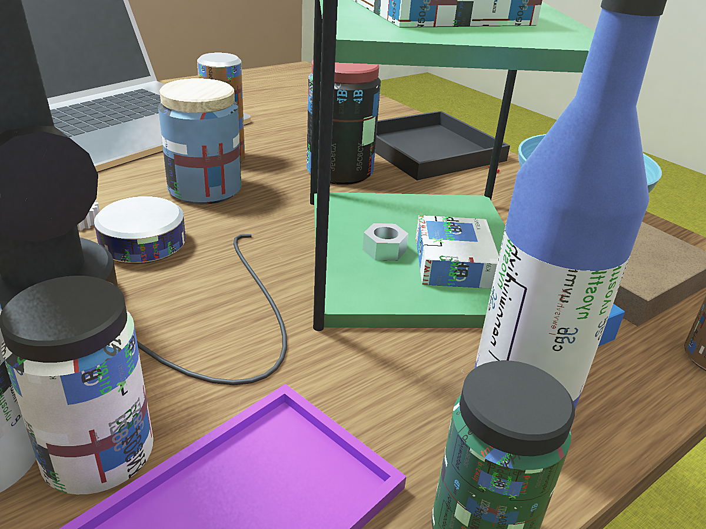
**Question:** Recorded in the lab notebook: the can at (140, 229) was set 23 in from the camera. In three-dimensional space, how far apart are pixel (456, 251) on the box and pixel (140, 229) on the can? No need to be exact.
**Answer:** 12 in.

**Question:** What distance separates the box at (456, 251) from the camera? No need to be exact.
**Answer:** 22 in.

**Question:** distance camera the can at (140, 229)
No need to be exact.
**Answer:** 23 in.

